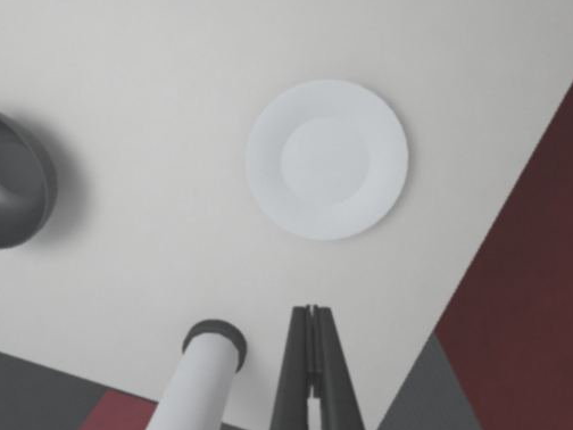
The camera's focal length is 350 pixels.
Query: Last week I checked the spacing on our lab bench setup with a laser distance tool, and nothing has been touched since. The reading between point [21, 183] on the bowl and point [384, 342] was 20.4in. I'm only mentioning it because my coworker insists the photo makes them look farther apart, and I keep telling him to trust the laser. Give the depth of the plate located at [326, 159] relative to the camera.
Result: approximately 15.9in
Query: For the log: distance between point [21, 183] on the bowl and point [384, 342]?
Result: 20.4in
